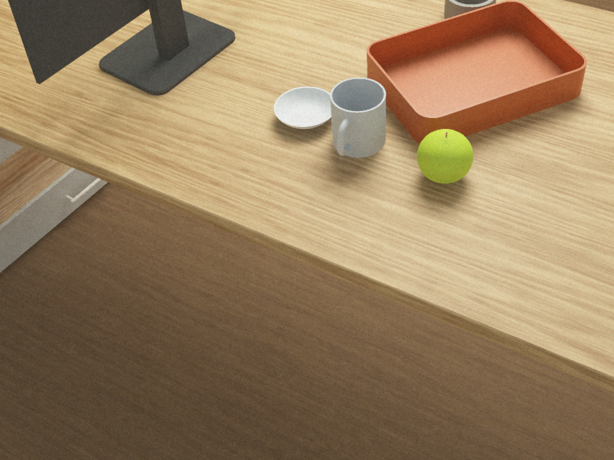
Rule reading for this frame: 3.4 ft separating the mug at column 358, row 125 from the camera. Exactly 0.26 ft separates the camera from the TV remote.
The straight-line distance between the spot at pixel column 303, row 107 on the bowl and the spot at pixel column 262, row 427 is 2.2 ft.
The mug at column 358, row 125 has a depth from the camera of 3.4 ft.
